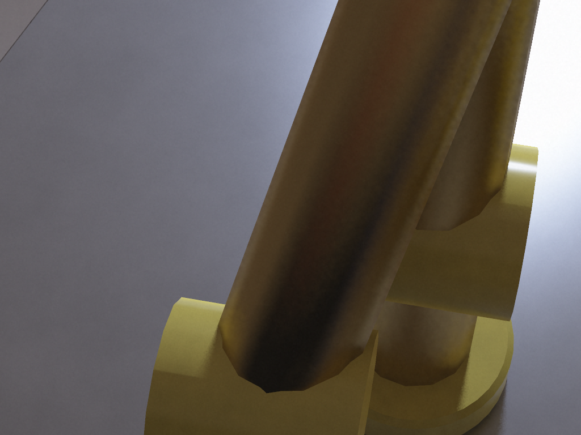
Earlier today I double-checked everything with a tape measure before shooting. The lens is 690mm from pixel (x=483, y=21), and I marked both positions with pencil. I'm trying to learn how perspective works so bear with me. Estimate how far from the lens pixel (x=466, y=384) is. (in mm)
971mm.
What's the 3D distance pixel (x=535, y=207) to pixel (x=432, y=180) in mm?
353mm.
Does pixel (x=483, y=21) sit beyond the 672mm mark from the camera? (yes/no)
Yes.
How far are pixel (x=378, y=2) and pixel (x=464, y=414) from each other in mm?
356mm.
